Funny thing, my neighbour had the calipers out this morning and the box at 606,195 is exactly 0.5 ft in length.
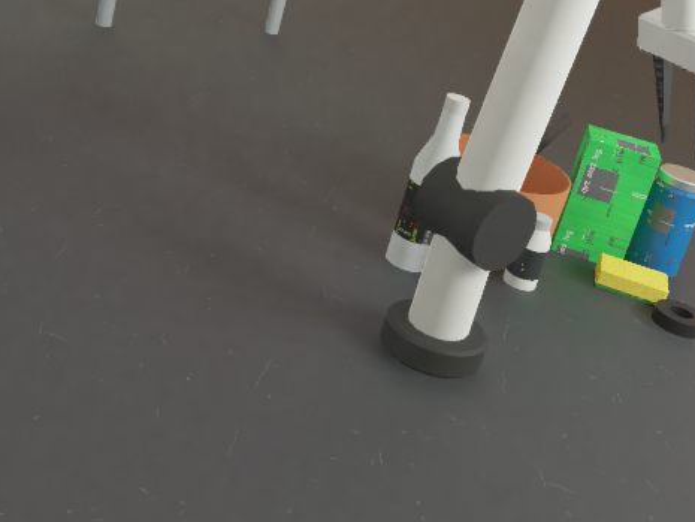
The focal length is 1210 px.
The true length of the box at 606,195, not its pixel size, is 0.5 ft.
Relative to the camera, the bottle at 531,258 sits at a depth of 4.2 ft.
